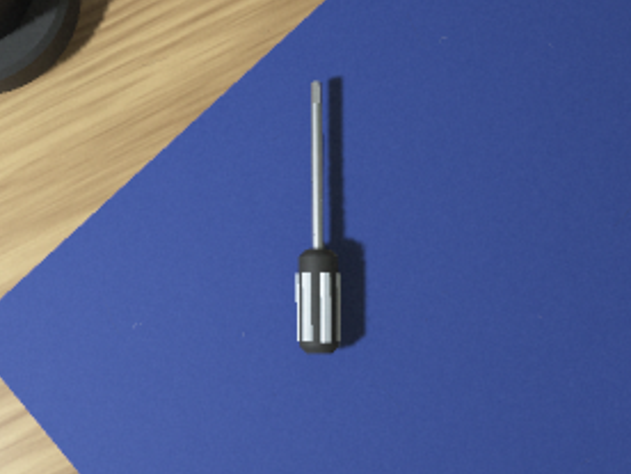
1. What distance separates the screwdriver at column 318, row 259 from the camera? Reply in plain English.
In camera coordinates, the screwdriver at column 318, row 259 has a depth of 38 cm.
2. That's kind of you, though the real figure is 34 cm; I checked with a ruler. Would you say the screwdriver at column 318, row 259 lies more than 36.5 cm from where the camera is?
No
